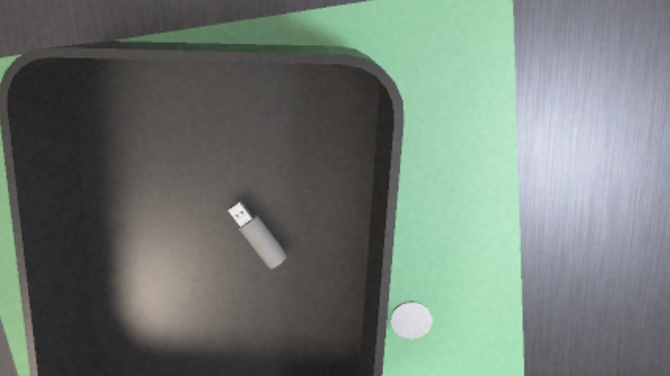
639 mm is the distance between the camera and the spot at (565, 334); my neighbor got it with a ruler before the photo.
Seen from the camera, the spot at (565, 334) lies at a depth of 639 mm.
